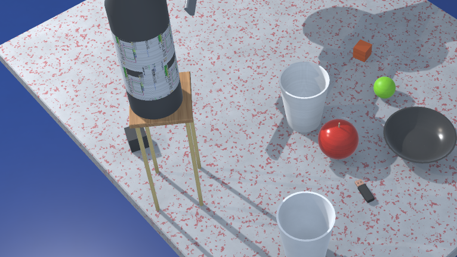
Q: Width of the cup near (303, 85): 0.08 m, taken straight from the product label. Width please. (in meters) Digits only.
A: 0.08
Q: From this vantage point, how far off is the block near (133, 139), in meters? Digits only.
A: 1.36
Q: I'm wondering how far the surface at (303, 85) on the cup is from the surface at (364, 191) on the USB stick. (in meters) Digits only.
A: 0.23
